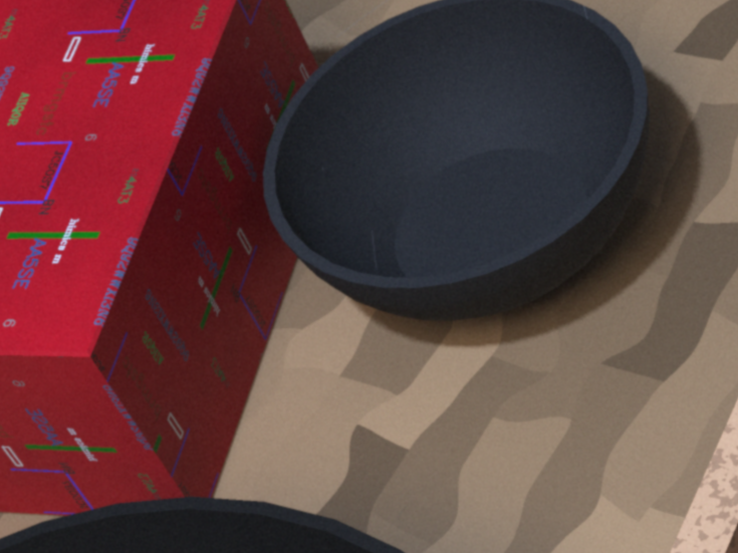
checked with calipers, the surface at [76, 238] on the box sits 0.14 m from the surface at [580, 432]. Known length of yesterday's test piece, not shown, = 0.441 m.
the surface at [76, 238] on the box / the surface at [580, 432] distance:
0.14 m
